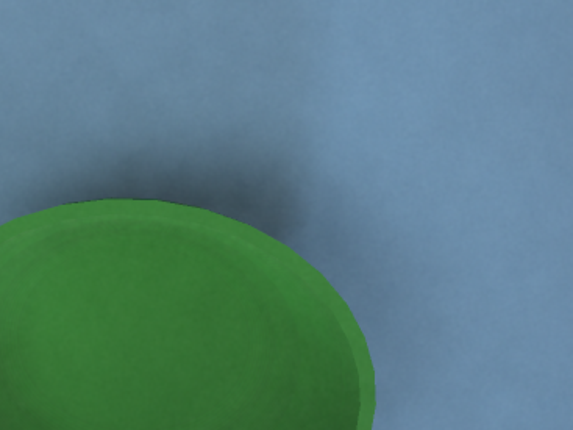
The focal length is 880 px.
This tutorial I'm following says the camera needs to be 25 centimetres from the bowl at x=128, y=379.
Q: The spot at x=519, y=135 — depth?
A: I'd estimate 18.1 centimetres.
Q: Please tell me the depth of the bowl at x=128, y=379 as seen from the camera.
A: 19.5 centimetres from the camera.
